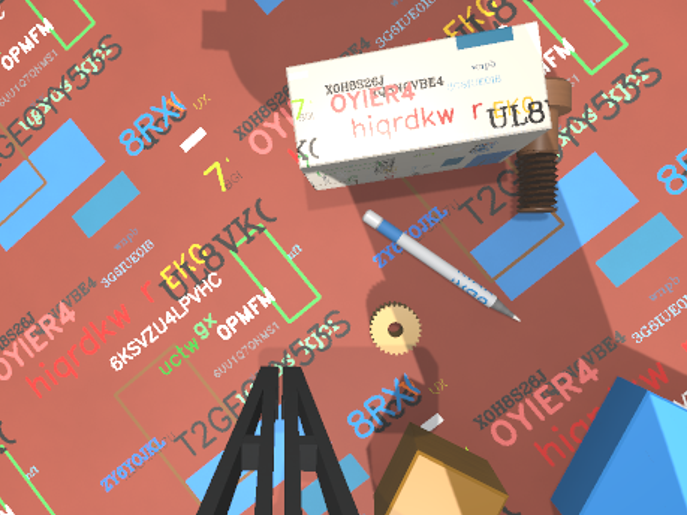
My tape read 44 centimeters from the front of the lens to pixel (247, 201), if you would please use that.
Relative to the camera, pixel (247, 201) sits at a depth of 44 centimeters.
